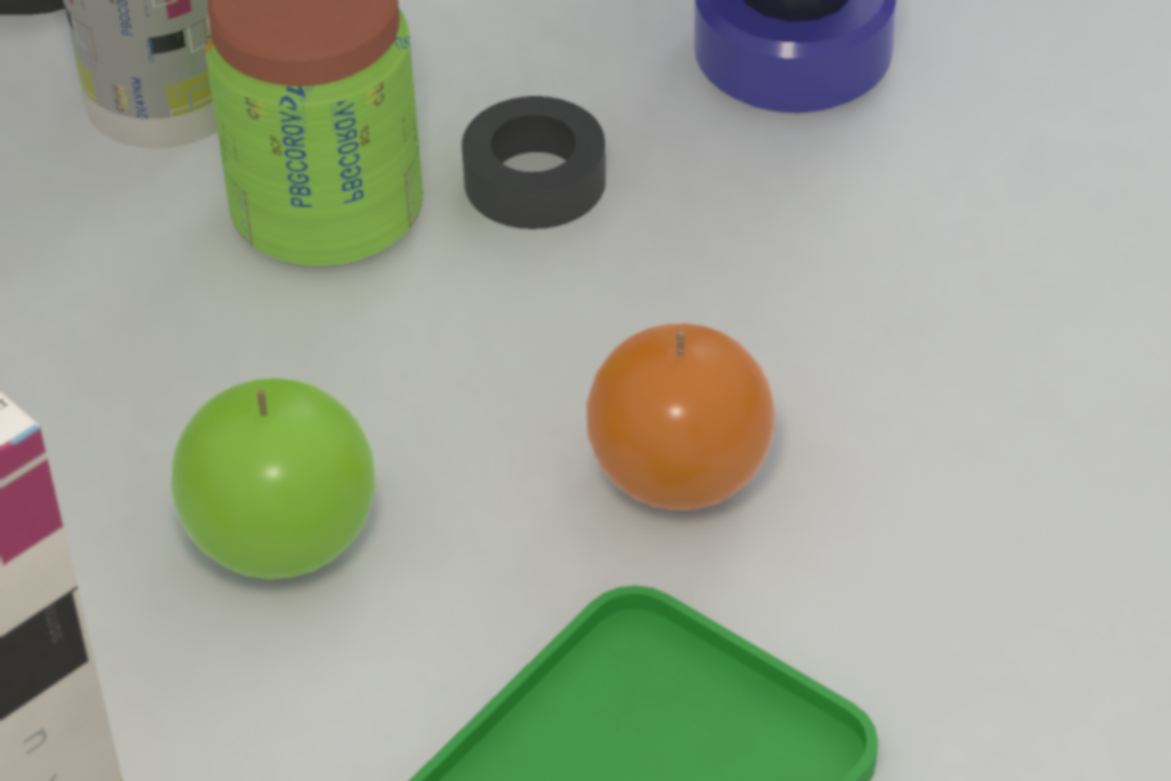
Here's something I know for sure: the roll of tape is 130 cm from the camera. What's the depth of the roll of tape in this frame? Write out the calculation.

Depth ≈ 130.0 cm (from the question)
There's nothing to calculate: the depth is 130.0 cm.
